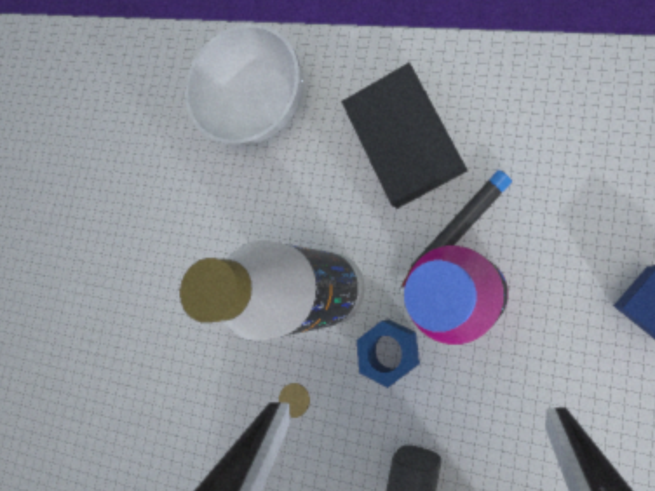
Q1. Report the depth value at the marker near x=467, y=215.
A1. 326 millimeters.

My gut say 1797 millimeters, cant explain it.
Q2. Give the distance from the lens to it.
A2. 326 millimeters.

